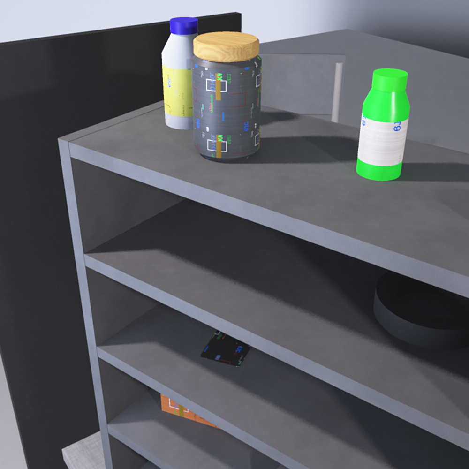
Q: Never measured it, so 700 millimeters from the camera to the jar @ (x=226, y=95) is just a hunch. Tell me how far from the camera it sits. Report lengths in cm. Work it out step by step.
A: Actual span ≈ 12.5 cm
Edge pixels: (226, 32), (226, 161)
Span in the image = 161 − 32 = 129 px
Focal length ≈ 630 px
Distance from the camera = focal length × actual span / span in the image = 630 × 12.5 / 129 = 61.0 cm
